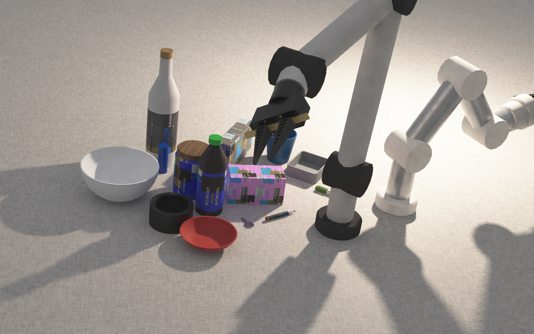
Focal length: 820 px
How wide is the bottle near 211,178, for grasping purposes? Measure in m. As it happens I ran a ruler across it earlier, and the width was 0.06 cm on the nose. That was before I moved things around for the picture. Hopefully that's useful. About 0.06 m, going by the photo. Is 0.06 cm a typo?
